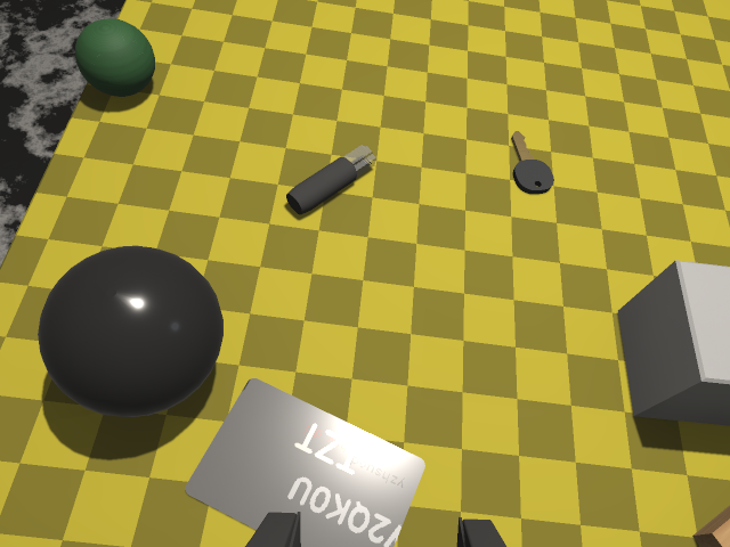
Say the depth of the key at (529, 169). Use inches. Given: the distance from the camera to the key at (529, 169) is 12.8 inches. 12.8
